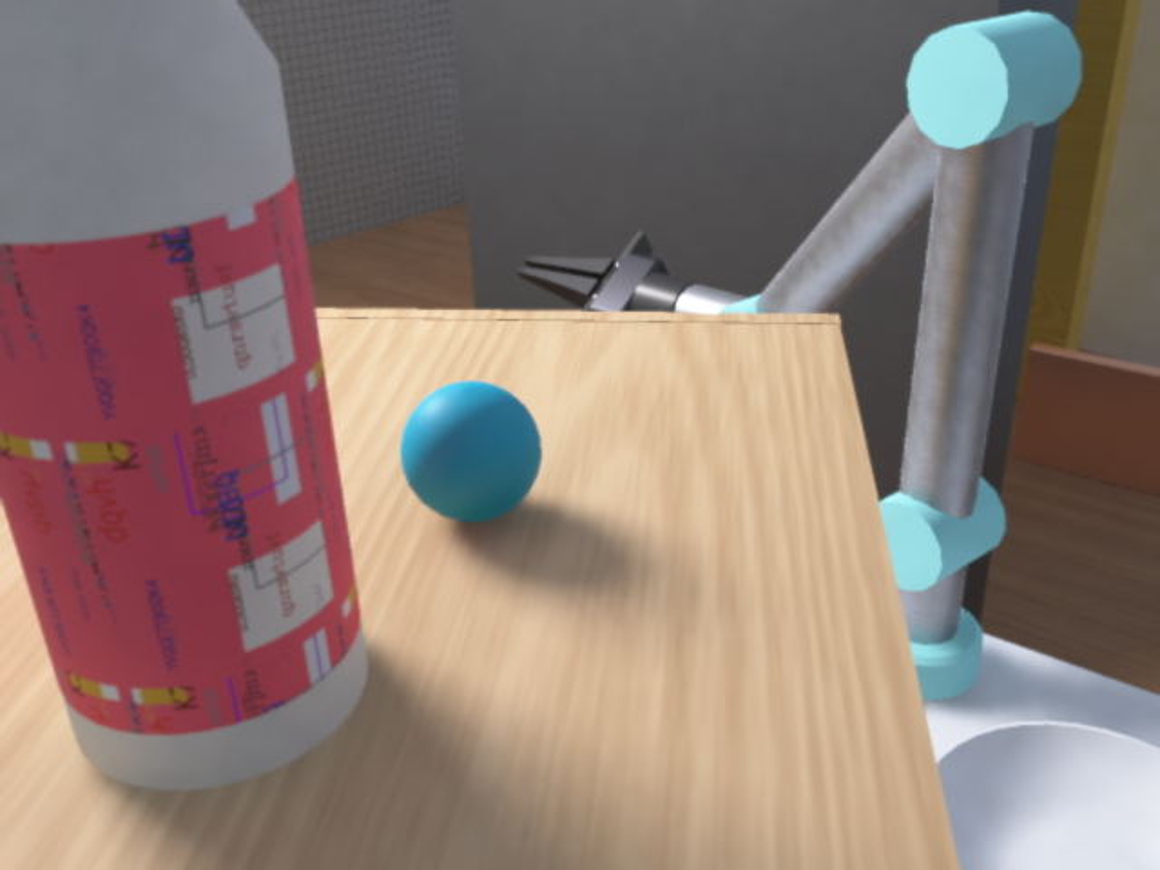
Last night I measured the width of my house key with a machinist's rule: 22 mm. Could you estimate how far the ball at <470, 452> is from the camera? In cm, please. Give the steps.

True size ≈ 3.8 cm
Opposite edges: (401, 451), (541, 451)
Apparent size = 541 - 401 = 140 px
Focal length ≈ 1150 px
Depth = focal length * true size / apparent size = 1150 * 3.8 / 140 = 31.2 cm
